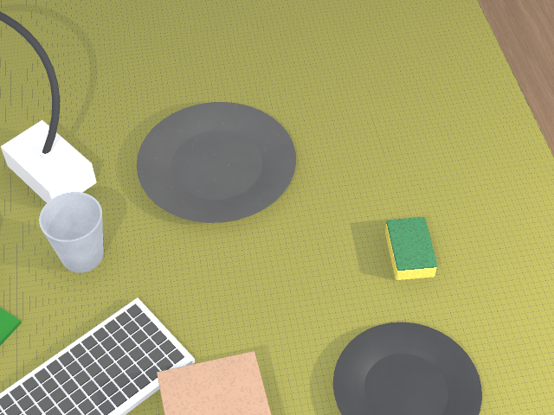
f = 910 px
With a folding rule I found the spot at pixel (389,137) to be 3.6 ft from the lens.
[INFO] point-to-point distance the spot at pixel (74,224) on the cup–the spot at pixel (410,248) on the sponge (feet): 1.2
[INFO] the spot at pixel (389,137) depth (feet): 3.6
